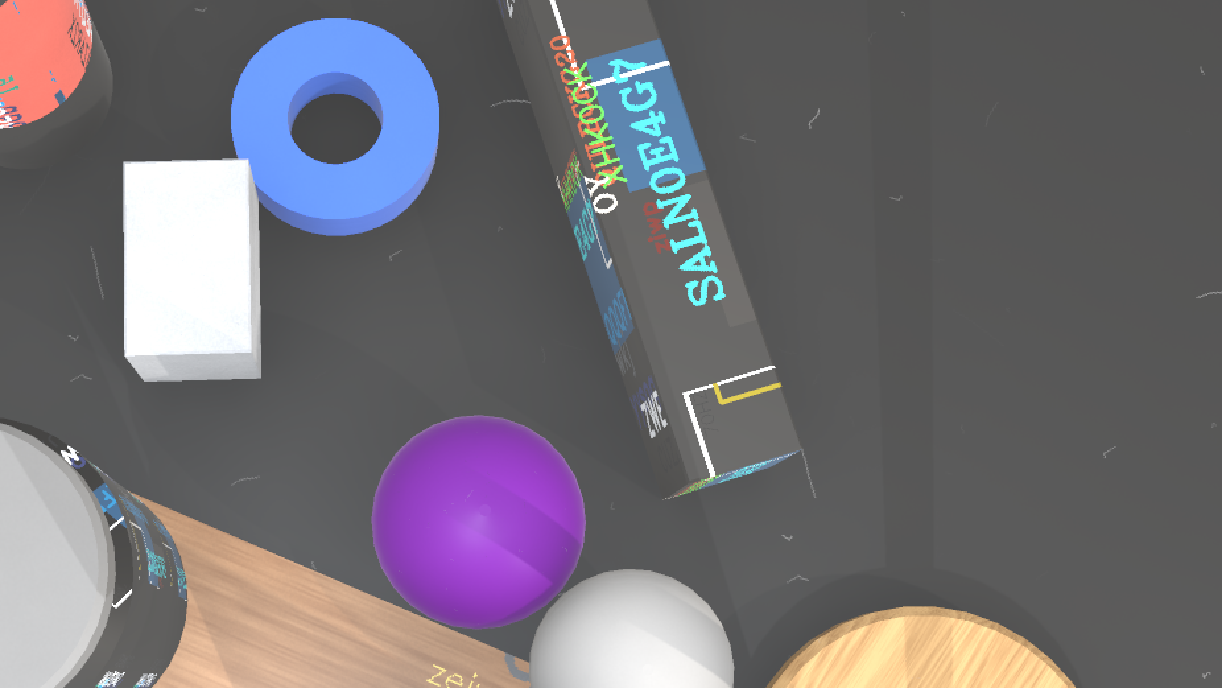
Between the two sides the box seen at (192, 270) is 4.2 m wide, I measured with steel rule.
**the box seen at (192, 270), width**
I think there's been a mix-up: it looks like 4.2cm, not 4.2 m.

